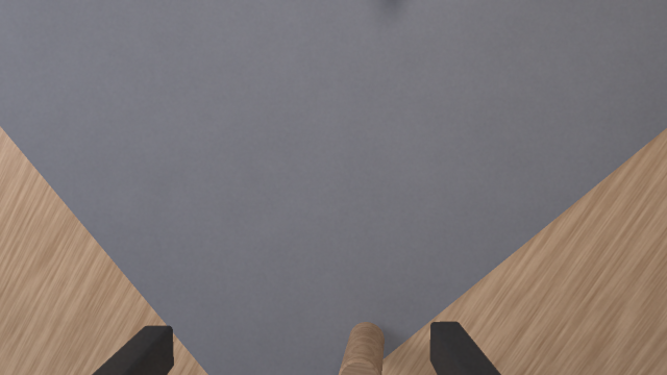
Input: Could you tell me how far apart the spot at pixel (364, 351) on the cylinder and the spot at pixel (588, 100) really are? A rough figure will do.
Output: Between the spot at pixel (364, 351) on the cylinder and the spot at pixel (588, 100), the distance is 21 centimeters.
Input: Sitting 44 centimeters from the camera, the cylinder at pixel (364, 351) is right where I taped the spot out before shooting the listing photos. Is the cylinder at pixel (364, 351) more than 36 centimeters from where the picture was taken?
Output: Yes.
